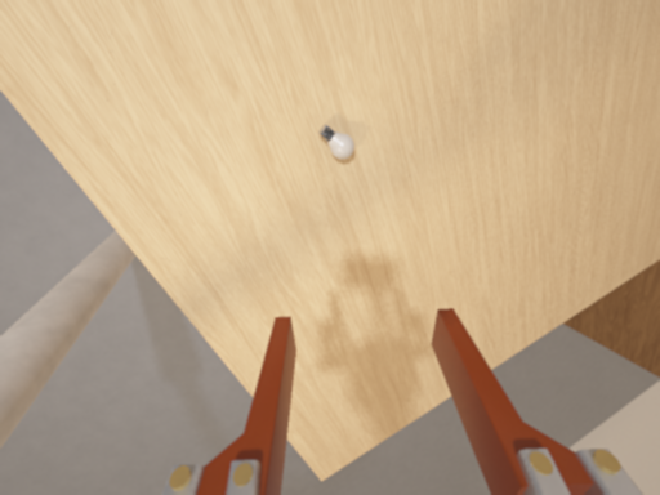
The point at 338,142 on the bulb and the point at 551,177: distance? About 34.2 centimeters.
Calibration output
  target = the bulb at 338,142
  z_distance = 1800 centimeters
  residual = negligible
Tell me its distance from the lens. That 1800 centimeters doesn't fit this picture. I'd estimate 26.9 centimeters.
